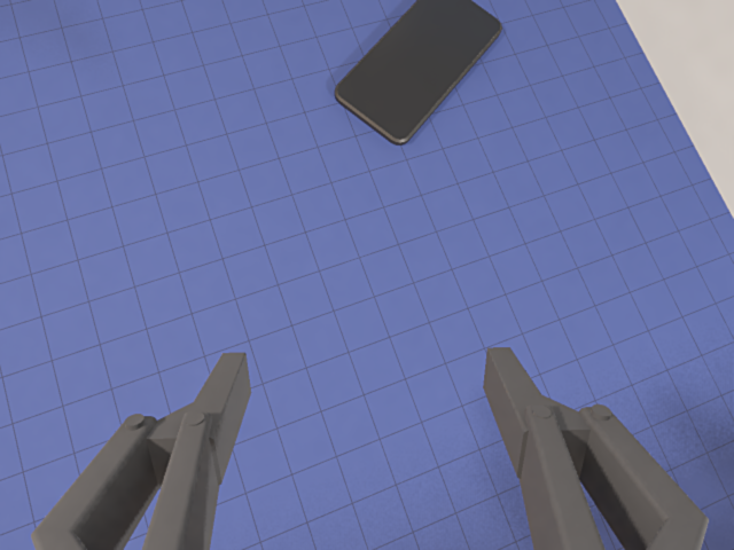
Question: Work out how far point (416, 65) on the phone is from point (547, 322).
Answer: 8.6 in

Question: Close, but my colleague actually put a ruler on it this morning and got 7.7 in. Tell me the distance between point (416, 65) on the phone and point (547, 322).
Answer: 7.7 in

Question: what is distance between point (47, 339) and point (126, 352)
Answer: 1.8 in

